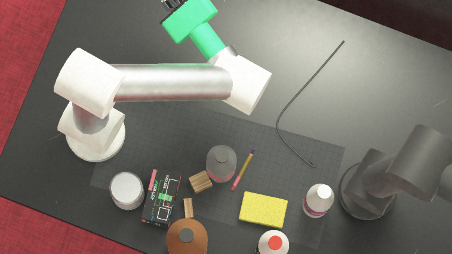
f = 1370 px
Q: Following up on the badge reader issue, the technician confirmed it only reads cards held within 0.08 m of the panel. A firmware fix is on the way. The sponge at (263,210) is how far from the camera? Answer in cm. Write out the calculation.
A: Physical span ≈ 9.9 cm
Opposite edges: (242, 205), (284, 214)
Span in the image = √((284 − 242)² + (214 − 205)²) = 43 px
Depth = focal length × physical span ÷ span in the image = 1370 × 9.9 ÷ 43 = 315.4 cm
